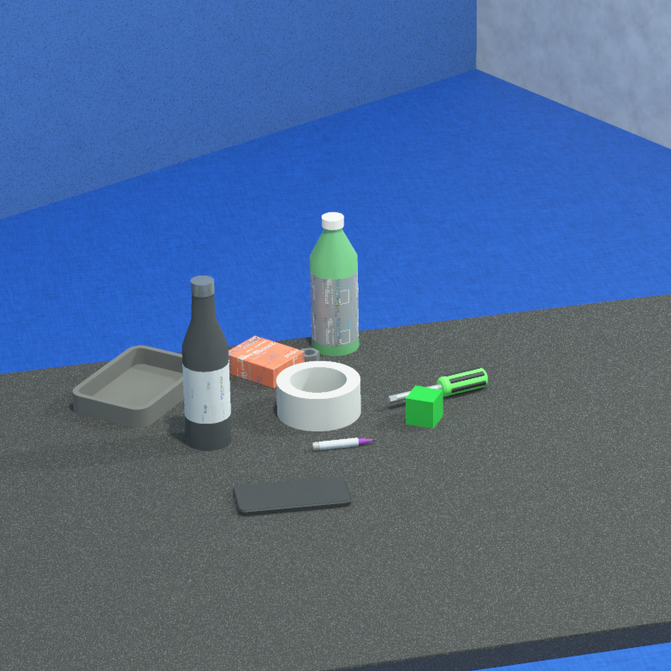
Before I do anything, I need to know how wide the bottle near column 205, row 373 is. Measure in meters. My estimate is 0.06m.
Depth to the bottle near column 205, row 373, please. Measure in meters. Depth: 3.99m.
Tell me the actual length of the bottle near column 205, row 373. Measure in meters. Probably 0.24m.
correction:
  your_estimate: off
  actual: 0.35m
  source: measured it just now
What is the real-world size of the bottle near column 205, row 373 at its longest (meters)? From what you told me, 0.35m.
